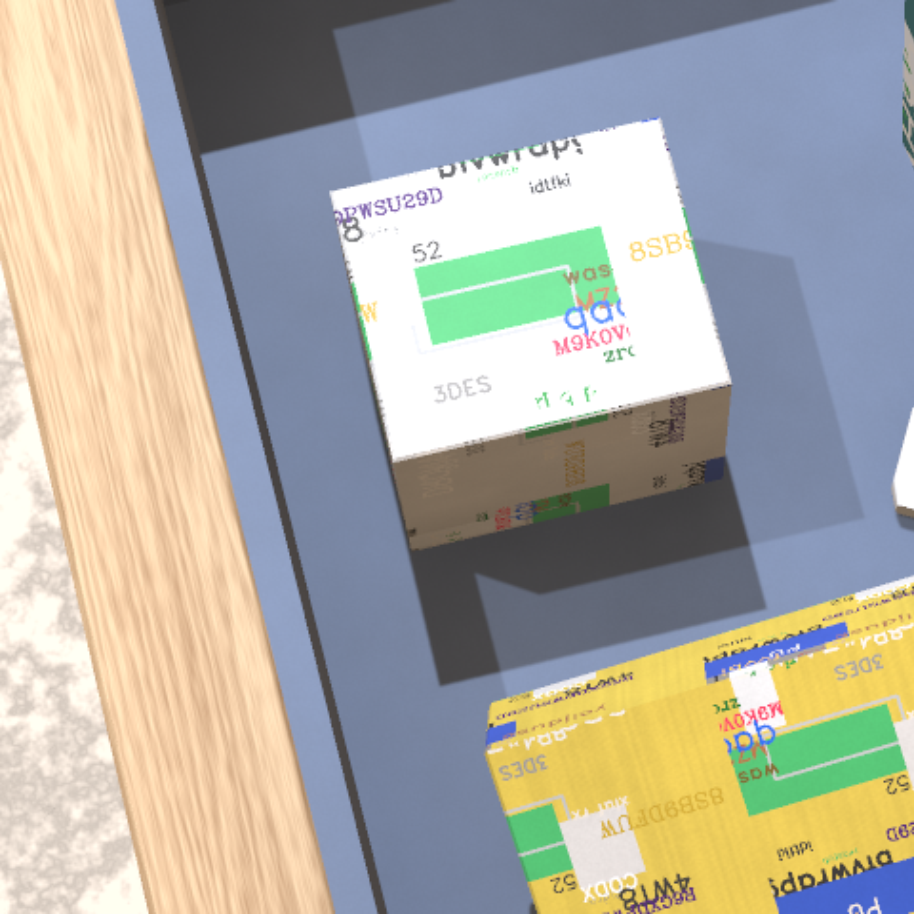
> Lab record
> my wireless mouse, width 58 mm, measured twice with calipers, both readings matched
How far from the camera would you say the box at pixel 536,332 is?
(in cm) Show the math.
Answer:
Real size: about 8.3 cm
Edges: (371, 371), (704, 293)
Size in pixels = sqrt((704 - 371)^2 + (371 - 293)^2) = 342 px
Focal length: about 3560 px
Depth = focal length * real size / size in pixels = 3560 * 8.3 / 342 = 86.4 cm
